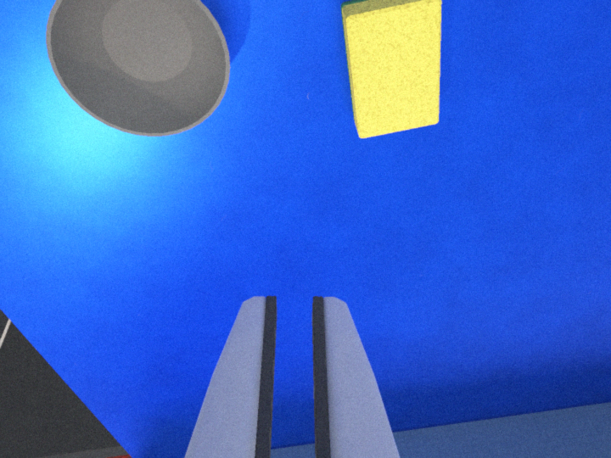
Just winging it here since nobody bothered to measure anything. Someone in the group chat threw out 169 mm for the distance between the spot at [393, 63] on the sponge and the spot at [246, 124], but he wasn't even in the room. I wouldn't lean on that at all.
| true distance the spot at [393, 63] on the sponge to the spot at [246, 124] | 134 mm |
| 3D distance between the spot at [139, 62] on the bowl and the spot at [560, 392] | 841 mm |
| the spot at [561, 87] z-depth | 431 mm |
